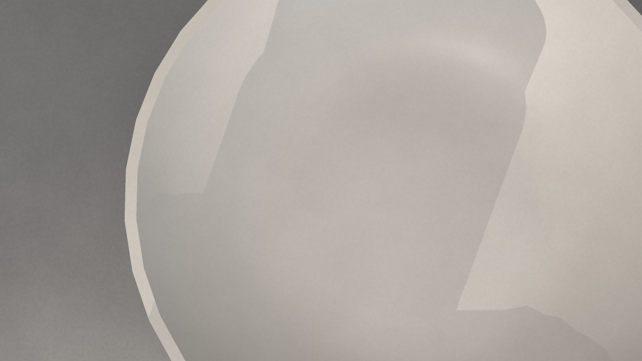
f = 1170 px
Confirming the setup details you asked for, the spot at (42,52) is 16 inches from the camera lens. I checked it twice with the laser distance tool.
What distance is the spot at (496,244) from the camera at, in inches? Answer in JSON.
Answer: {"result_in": 15}
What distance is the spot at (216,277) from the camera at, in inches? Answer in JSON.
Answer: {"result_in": 15}
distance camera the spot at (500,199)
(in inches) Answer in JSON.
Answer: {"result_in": 15}
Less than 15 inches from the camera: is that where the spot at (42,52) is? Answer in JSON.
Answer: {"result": false}
